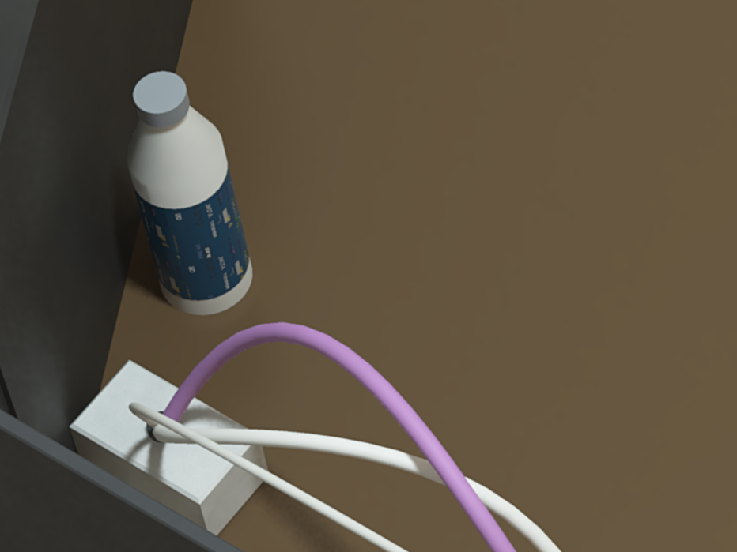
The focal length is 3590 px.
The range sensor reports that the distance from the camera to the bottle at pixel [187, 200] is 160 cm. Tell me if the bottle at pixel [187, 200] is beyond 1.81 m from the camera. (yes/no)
no
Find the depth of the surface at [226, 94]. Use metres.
1.75 m.
